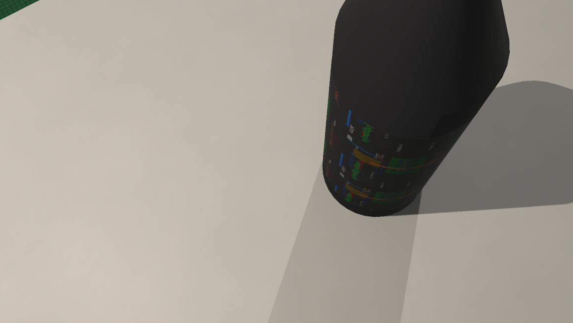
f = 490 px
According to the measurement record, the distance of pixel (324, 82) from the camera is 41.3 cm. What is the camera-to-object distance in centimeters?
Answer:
41.3 centimetres
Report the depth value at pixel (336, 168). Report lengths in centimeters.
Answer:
approximately 32.2 centimetres
